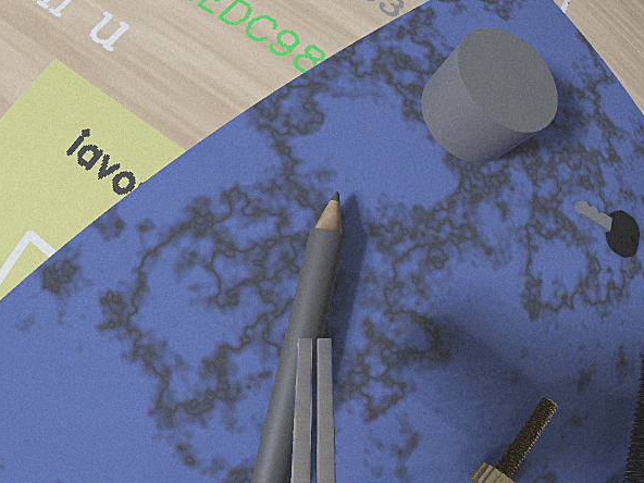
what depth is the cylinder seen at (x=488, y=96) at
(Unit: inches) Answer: 6 inches
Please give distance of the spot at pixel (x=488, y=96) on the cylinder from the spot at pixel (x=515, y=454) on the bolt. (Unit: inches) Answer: 5.1 inches
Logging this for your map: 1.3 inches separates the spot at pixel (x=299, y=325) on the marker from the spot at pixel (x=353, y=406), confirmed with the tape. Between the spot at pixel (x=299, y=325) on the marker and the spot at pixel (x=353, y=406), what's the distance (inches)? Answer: 1.3 inches
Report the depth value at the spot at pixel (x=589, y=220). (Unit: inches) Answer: 6.8 inches
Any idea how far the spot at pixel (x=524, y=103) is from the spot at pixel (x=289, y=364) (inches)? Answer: 4.4 inches
